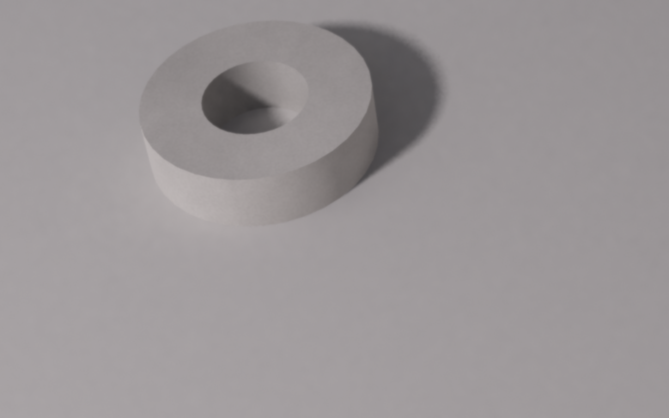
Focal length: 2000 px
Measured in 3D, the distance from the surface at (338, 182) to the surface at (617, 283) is 87 mm.
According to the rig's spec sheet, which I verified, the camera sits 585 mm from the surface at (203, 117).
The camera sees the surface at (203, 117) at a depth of 585 mm.
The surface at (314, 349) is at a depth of 542 mm.
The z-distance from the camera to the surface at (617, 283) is 546 mm.
